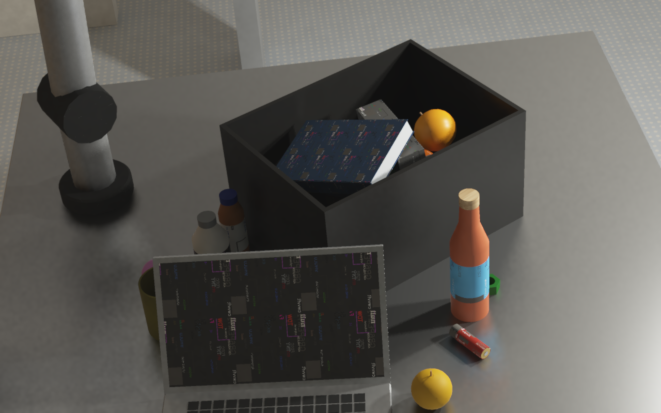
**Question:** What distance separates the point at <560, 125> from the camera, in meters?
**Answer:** ~2.38 m

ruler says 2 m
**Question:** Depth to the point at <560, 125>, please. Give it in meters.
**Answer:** 2 m

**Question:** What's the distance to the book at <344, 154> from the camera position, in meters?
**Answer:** ~1.71 m

